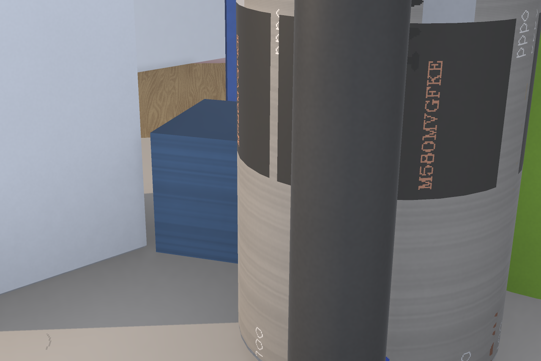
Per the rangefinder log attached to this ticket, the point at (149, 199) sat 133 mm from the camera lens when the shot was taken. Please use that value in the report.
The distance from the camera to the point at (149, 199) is 133 mm.
